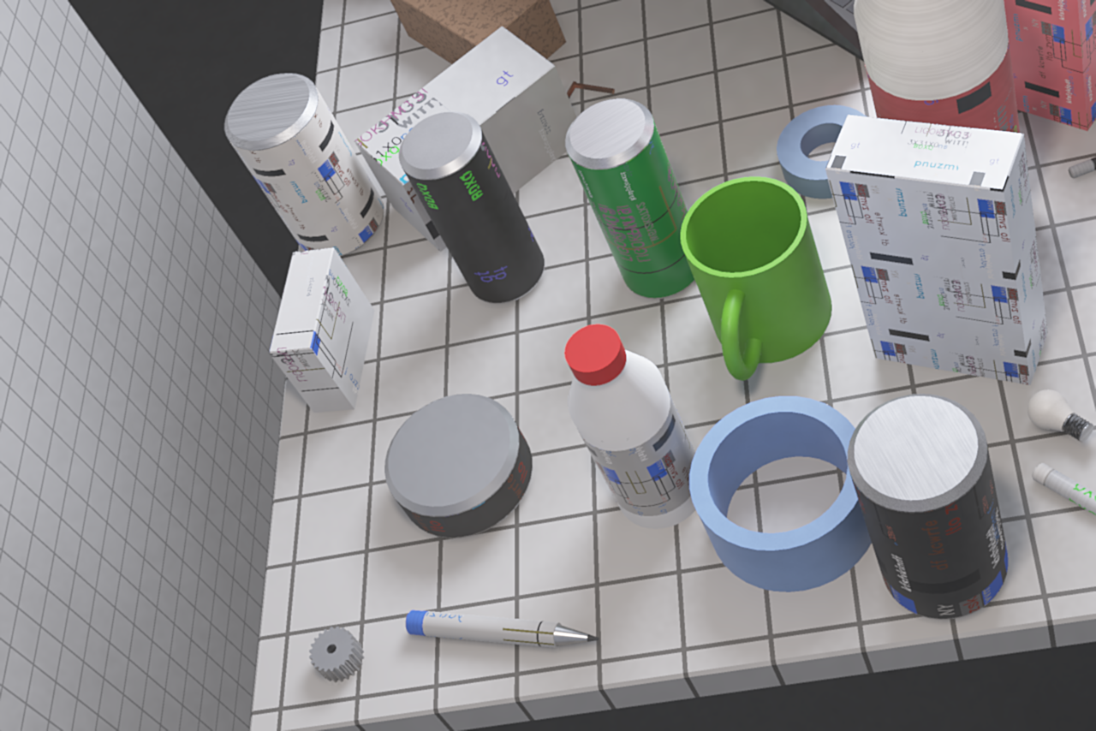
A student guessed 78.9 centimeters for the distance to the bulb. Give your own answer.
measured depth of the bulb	90.2 centimeters
